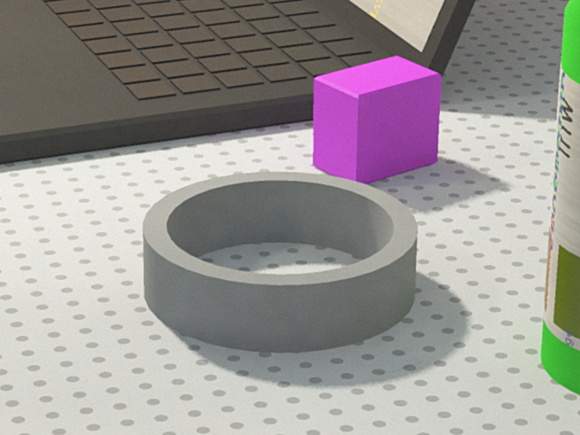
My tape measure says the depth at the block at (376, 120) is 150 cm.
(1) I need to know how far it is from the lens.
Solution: 150 cm
